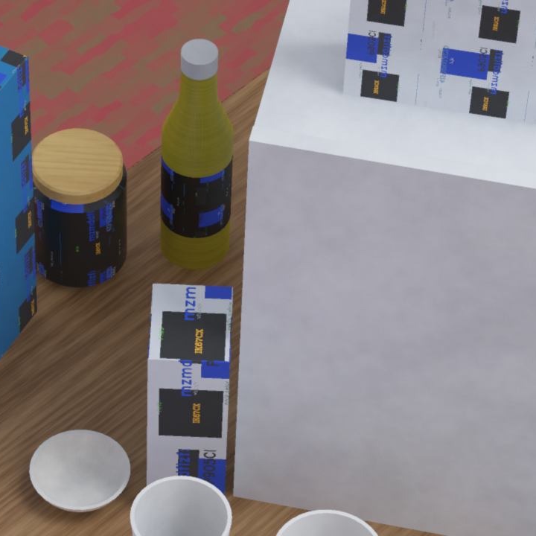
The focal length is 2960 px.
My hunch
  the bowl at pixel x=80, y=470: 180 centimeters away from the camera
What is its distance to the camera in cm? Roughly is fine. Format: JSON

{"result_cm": 239}

